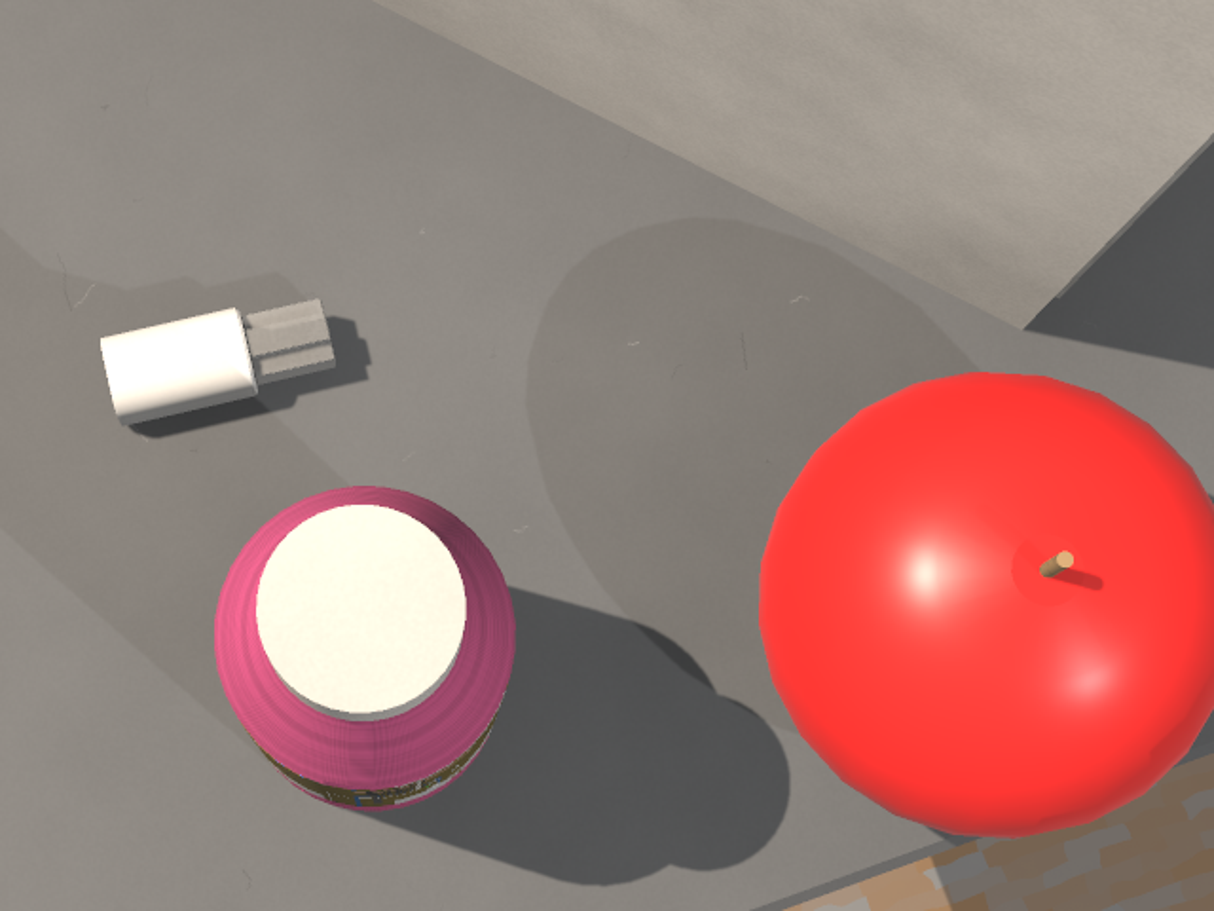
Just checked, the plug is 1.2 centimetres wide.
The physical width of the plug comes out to 1.2 centimetres.
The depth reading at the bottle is 25.5 centimetres.
